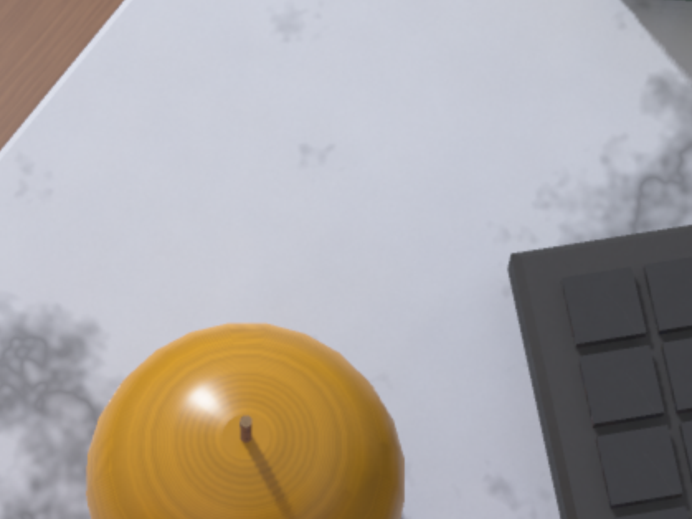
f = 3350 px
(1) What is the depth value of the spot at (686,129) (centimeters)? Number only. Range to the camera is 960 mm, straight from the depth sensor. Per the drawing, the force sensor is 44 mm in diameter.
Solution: 96
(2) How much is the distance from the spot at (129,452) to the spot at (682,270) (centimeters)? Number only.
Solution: 17.1
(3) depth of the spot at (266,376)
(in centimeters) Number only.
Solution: 85
